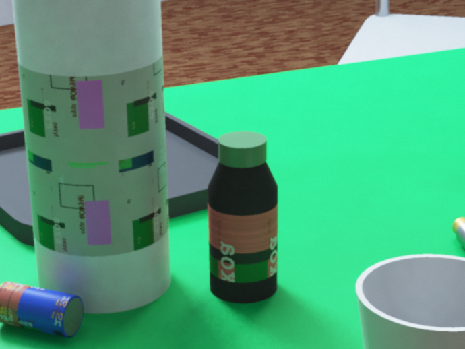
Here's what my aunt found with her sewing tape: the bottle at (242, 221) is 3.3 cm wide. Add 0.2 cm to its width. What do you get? Going by the figure you gave, it's 3.5 cm.
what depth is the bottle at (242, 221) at The camera is 55.6 cm from the bottle at (242, 221).
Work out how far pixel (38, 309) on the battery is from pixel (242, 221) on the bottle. 10.5 cm
